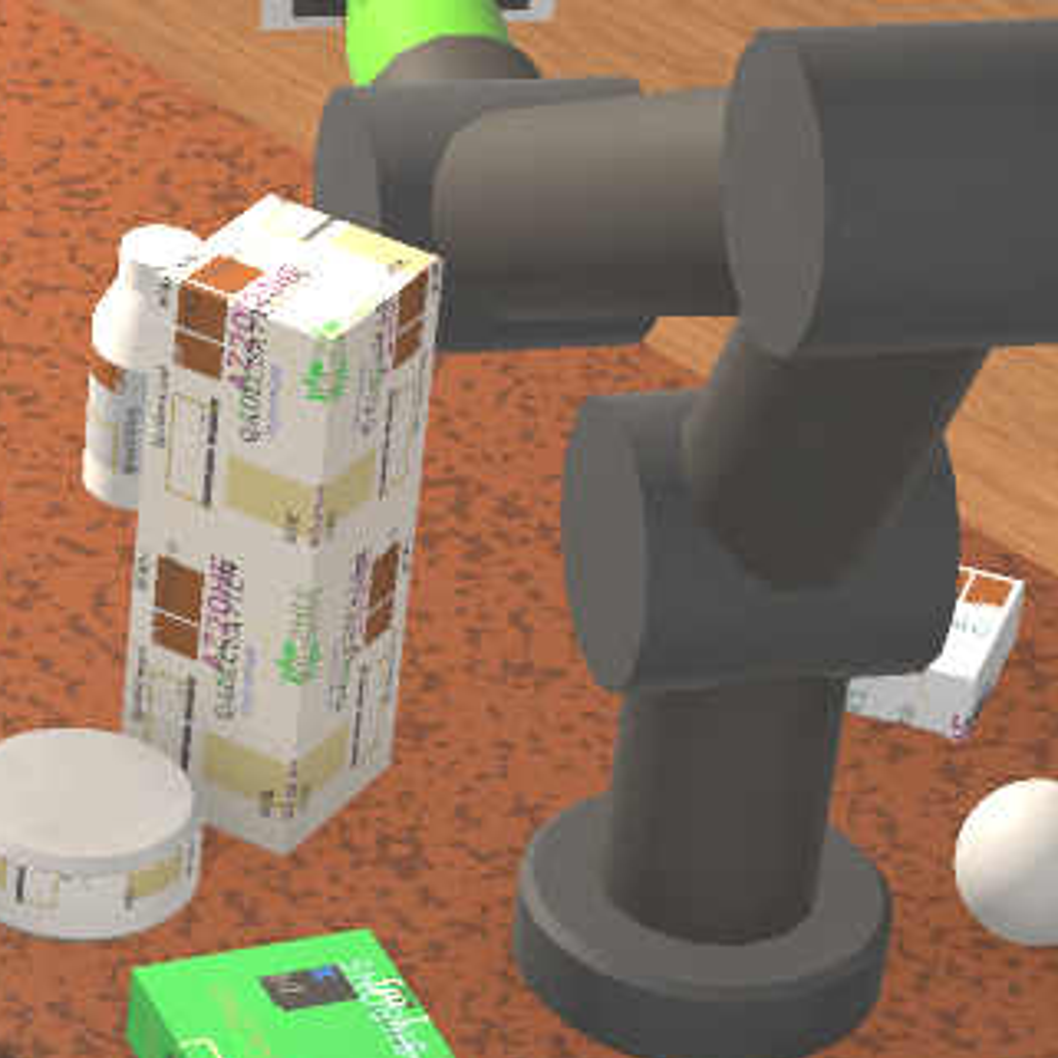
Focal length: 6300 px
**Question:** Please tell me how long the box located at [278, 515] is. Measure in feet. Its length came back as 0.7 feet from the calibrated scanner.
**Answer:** 0.7 feet

